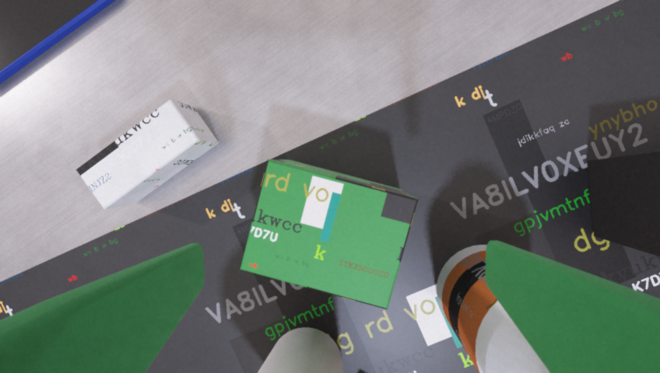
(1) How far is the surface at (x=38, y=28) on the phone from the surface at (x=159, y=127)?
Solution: About 11.1 centimetres.
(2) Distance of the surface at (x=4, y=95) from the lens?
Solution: About 25.5 centimetres.
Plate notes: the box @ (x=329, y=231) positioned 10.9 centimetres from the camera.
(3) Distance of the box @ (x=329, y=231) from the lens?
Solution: 10.9 centimetres.
